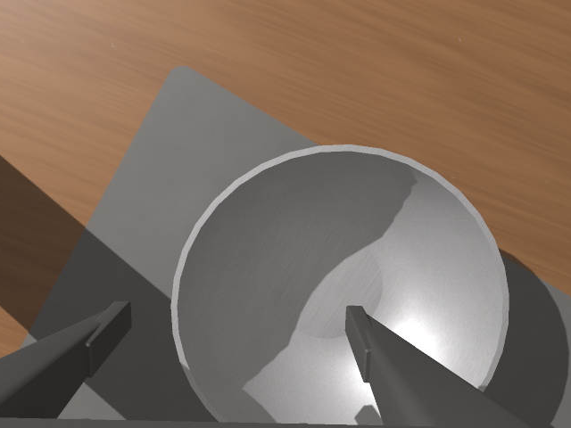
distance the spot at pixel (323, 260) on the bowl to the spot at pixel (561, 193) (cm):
14.6
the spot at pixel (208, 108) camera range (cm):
23.6
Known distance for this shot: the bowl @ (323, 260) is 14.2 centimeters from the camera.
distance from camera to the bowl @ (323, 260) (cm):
14.2
